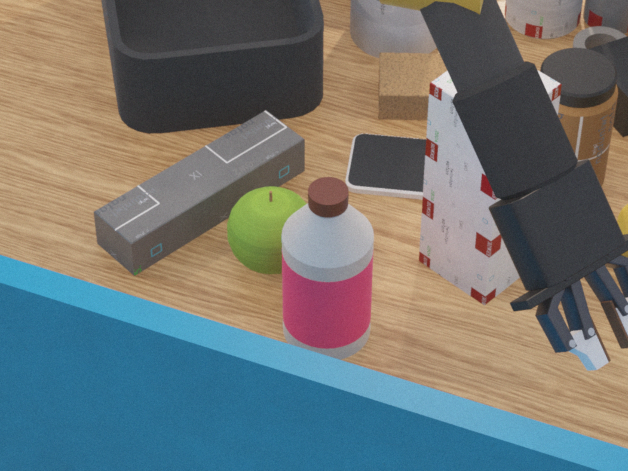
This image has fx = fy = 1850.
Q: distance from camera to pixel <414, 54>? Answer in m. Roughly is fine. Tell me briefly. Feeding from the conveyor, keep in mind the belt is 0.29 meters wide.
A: I'd estimate 1.66 meters.
